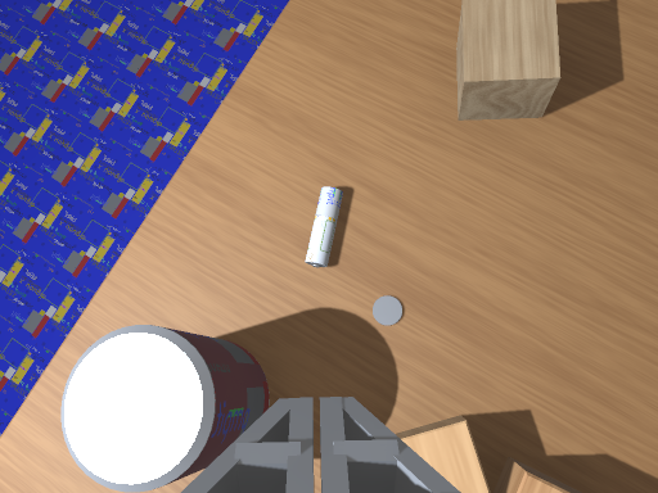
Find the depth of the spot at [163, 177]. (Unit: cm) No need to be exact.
Depth: 141 cm.
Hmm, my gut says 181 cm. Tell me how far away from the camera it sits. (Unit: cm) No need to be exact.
I'd estimate 141 cm.
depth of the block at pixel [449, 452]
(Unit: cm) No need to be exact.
30 cm from the camera.
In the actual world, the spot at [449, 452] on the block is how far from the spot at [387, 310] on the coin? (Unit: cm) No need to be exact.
Estimated: 10 cm.
